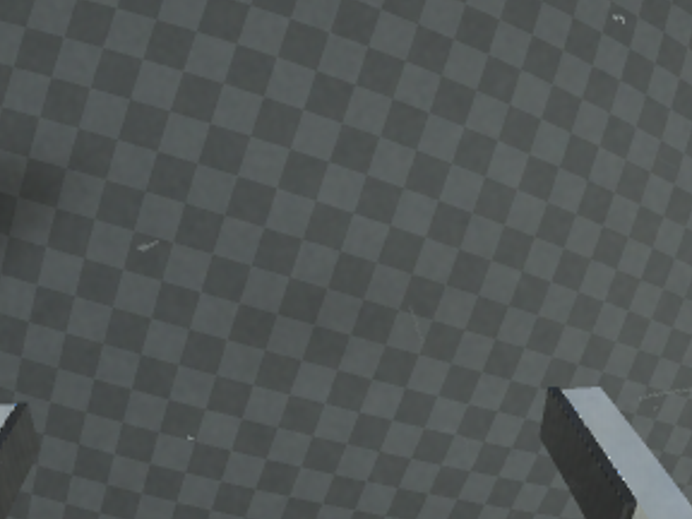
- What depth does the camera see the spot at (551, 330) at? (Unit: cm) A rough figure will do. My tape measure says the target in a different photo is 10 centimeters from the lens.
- 16 centimeters.
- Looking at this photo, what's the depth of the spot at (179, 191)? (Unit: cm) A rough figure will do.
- 13 centimeters.
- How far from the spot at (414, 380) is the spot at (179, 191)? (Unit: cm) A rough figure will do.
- 7 centimeters.
